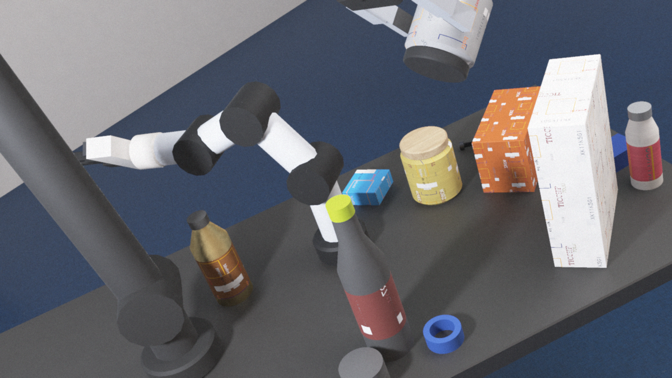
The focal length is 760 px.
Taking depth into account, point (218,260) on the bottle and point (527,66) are 1.963 m apart.
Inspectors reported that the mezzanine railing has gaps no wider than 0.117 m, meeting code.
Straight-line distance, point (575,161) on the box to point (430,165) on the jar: 0.29 m.
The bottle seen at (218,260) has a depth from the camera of 1.101 m.
